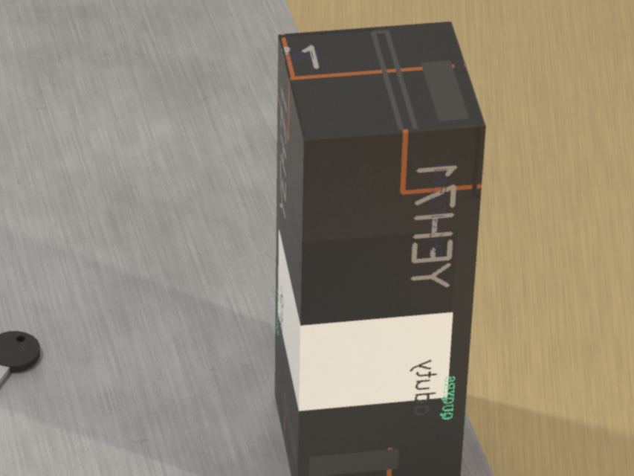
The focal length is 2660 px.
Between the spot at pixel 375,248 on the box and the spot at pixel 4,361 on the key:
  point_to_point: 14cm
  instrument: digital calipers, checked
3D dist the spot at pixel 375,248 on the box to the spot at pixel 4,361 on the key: 14cm
